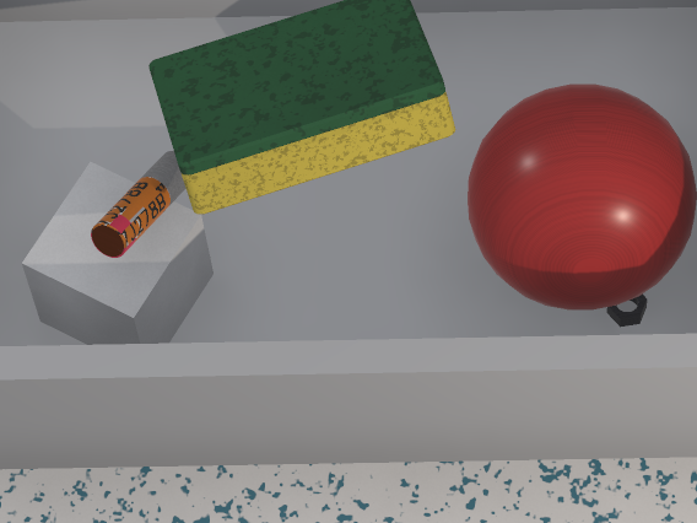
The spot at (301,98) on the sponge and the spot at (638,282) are 14 cm apart.
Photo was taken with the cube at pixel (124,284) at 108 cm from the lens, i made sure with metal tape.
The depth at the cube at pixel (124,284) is 108 cm.
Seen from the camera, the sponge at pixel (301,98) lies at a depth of 107 cm.
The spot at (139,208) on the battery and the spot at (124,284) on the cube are 3 cm apart.
